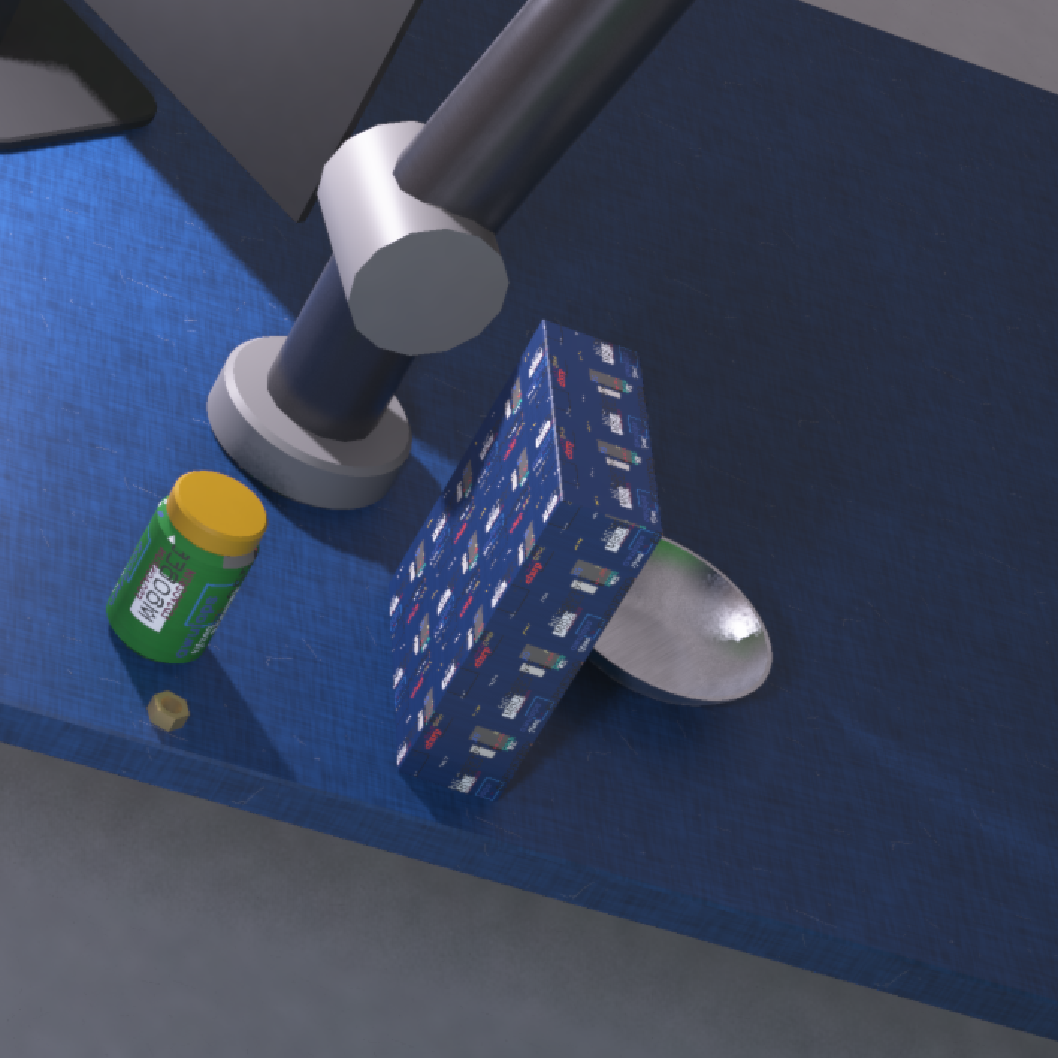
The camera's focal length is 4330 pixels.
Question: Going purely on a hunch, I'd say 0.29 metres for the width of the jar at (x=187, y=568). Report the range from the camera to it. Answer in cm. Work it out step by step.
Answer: Real size ≈ 6.0 cm
Endpoints: (139, 541), (235, 593)
Apparent size = √((235 - 139)² + (593 - 541)²) = 109 px
Distance from the camera = focal length × real size / apparent size = 4330 × 6.0 / 109 = 238.3 cm
